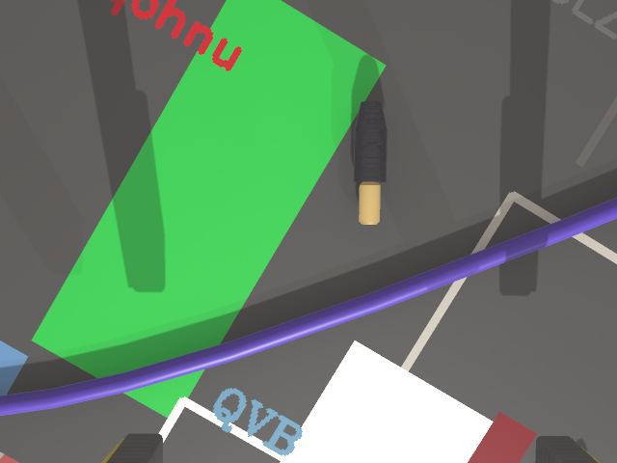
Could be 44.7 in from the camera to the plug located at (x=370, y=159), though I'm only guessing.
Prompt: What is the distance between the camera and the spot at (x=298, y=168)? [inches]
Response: about 6.1 in

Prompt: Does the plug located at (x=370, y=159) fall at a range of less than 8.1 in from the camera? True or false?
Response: true

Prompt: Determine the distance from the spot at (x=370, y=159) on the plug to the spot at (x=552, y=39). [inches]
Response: about 2.3 in

